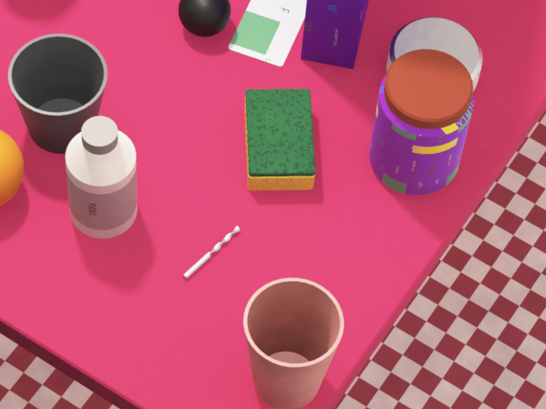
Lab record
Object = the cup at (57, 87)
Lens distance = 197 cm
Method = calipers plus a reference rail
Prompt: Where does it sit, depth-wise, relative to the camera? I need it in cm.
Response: 197cm

